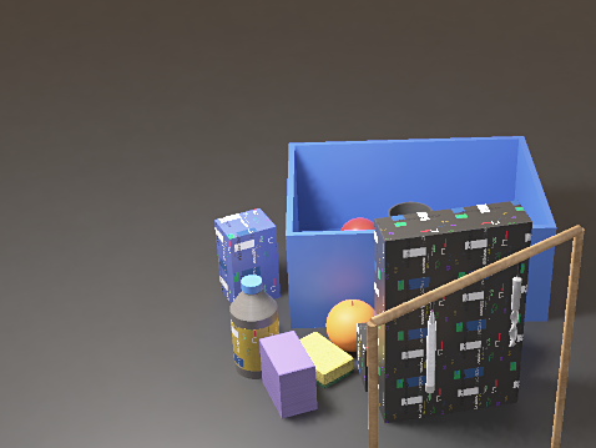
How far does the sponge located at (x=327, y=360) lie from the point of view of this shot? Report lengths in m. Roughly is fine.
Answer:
1.6
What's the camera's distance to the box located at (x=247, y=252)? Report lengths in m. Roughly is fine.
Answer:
1.7
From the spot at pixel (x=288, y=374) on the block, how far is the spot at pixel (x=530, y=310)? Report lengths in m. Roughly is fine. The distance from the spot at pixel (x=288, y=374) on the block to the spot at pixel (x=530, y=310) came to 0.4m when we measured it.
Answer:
0.4
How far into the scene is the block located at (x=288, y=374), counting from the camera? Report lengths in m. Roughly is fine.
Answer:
1.4
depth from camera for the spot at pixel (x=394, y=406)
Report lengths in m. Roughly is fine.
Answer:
1.4
